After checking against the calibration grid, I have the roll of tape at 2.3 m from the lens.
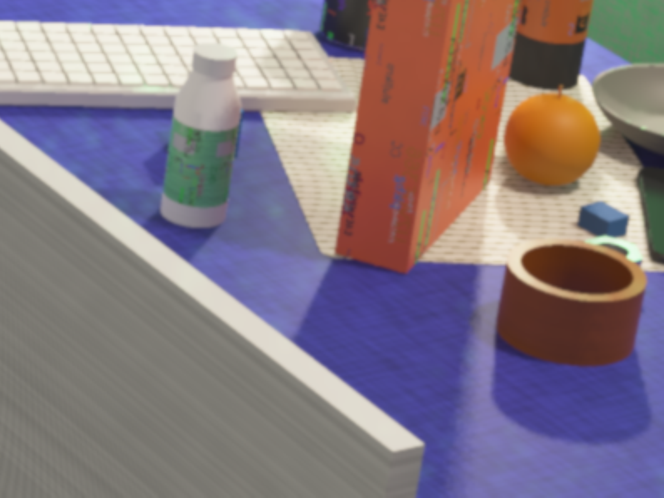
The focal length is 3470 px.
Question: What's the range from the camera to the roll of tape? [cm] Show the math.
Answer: Distance = 230.0 cm, as given
Answer: 230.0 cm
